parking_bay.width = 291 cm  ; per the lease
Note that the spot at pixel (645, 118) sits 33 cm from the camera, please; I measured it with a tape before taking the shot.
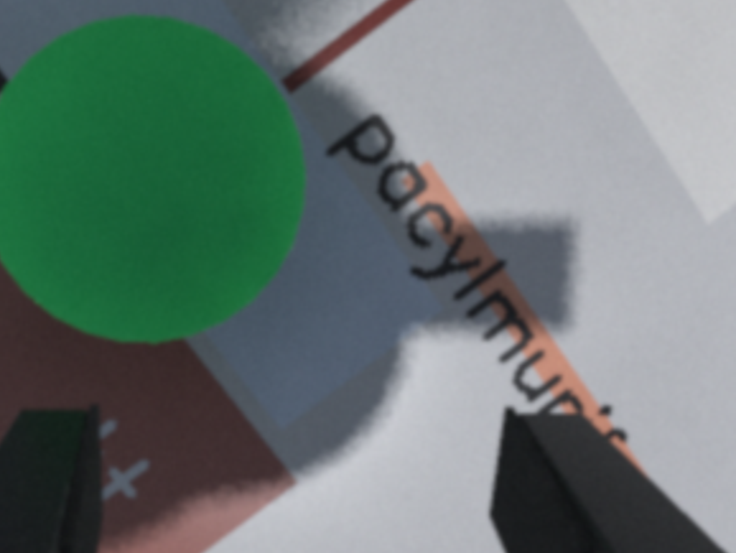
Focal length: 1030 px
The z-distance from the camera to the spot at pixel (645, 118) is 33 cm.
